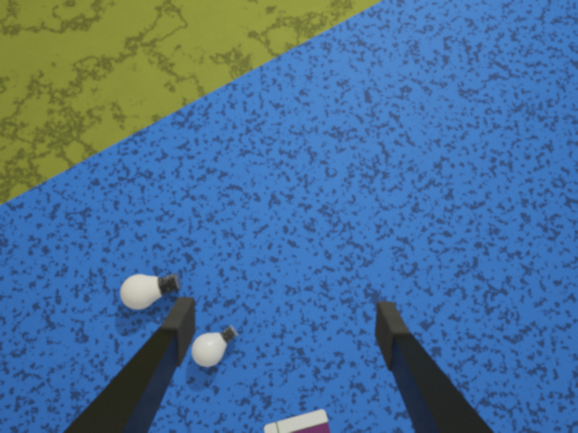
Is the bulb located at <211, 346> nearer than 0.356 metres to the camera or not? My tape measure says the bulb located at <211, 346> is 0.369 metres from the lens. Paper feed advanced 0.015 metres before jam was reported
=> no
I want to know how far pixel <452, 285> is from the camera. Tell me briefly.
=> Along the camera's viewing axis, pixel <452, 285> is 0.41 metres out.
